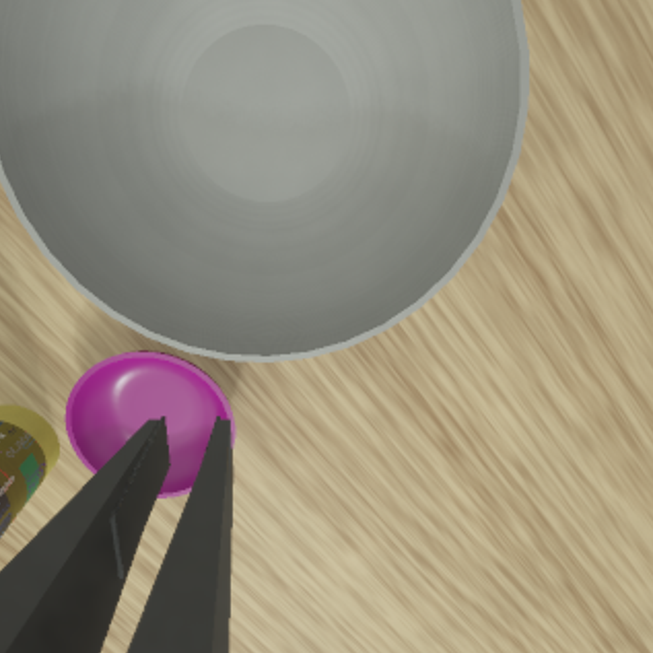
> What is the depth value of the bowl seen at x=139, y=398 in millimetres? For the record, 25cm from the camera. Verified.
250 mm
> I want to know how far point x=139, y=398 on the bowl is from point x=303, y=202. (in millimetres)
133 mm
